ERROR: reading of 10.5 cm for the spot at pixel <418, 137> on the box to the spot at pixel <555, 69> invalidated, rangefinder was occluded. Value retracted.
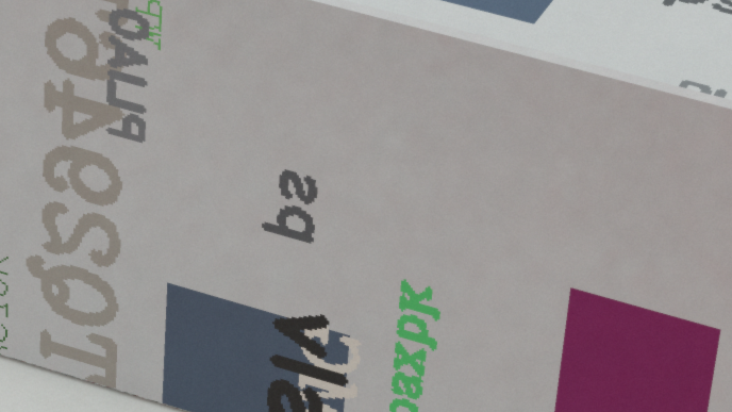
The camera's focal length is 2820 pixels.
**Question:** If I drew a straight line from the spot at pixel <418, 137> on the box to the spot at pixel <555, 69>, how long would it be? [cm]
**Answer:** 2.3

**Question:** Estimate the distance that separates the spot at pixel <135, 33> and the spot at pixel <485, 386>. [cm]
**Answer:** 6.8

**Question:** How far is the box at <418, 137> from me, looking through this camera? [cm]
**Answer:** 37.2

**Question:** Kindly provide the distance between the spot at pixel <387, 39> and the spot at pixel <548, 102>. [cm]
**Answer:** 2.3

